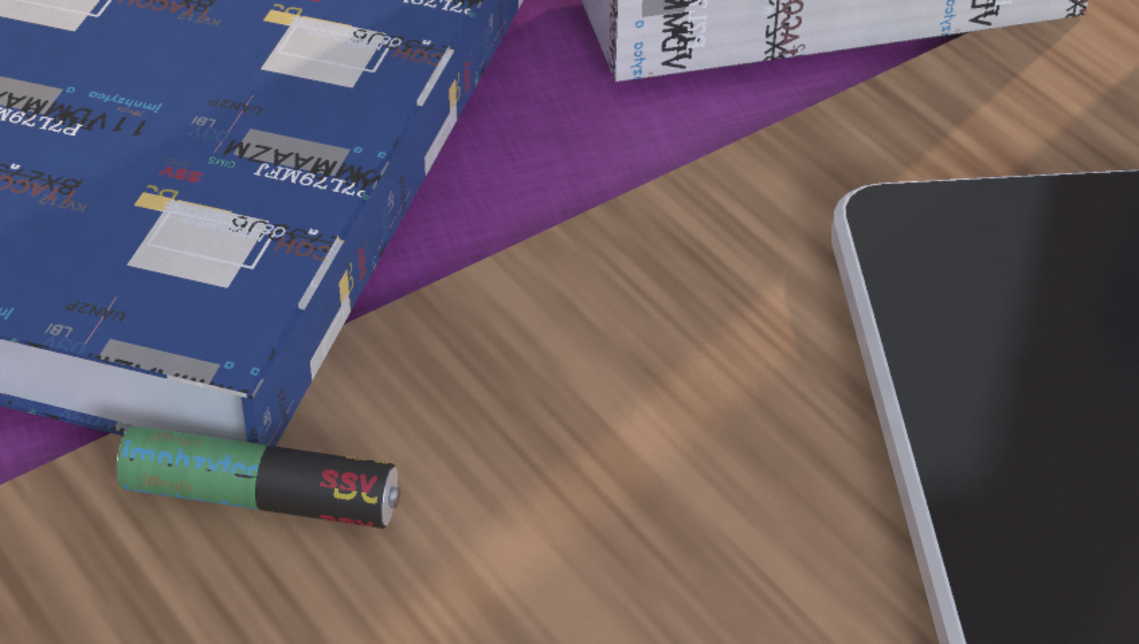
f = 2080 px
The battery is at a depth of 329 mm.
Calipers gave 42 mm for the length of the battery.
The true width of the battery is 9 mm.
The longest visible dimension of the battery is 42 mm.
